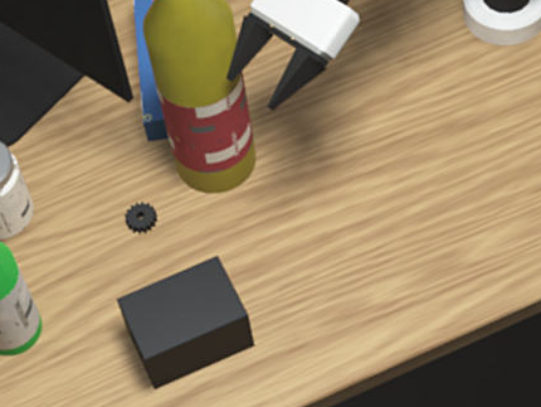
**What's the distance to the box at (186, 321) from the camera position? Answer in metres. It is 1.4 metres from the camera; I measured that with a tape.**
1.4

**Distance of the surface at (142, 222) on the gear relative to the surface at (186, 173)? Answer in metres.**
0.07

